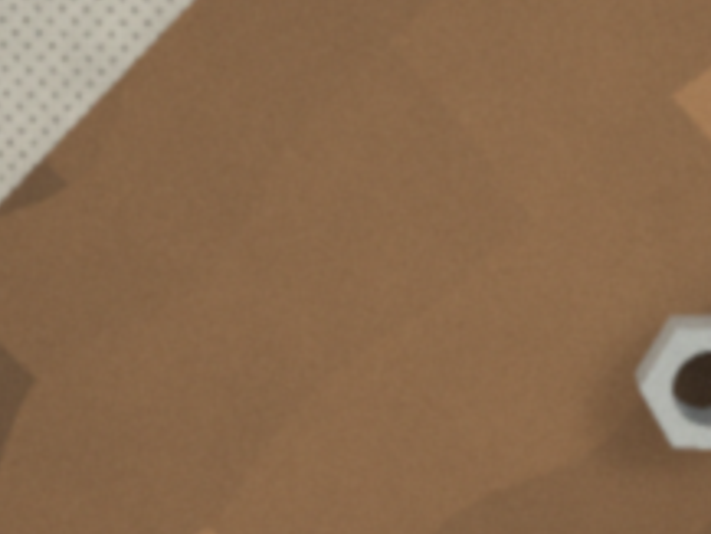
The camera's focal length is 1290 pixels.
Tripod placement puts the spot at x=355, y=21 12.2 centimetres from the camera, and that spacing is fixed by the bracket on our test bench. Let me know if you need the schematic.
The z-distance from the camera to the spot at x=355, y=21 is 12.2 centimetres.
